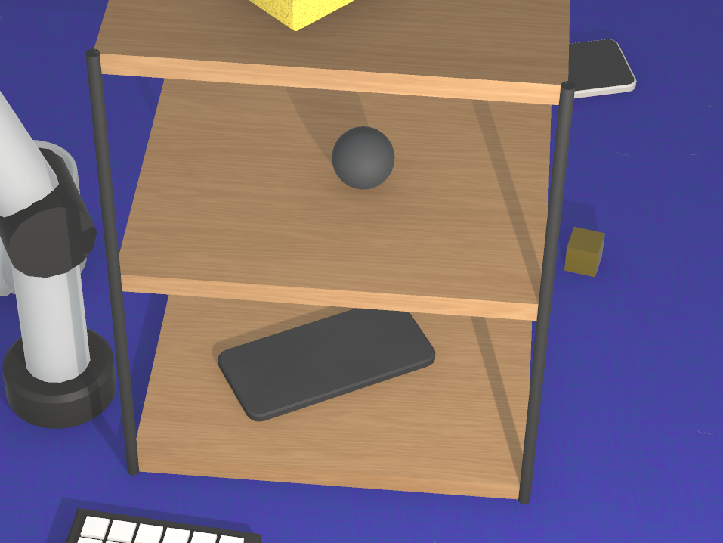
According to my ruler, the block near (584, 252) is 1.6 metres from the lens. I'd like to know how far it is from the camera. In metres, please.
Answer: 1.6 metres
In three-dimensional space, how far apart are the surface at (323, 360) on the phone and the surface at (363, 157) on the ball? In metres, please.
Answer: 0.21 metres
